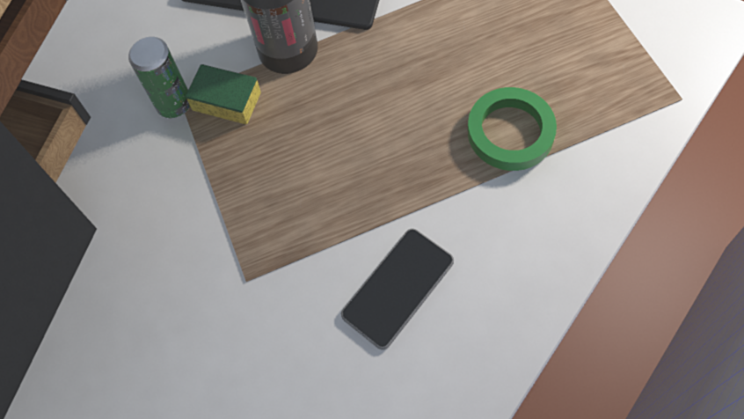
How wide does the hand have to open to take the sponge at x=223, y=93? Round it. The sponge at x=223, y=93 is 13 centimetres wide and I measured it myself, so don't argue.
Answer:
13 centimetres
